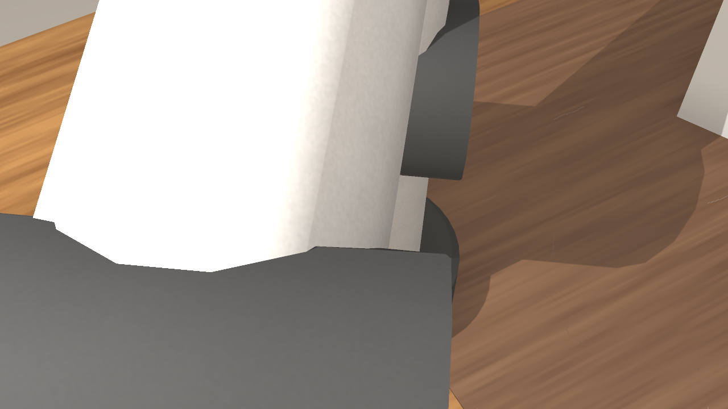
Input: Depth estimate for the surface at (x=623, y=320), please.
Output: 0.472 m
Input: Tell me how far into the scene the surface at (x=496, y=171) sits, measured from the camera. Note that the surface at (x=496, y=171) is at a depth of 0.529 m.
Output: 0.529 m
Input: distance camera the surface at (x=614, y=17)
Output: 0.611 m
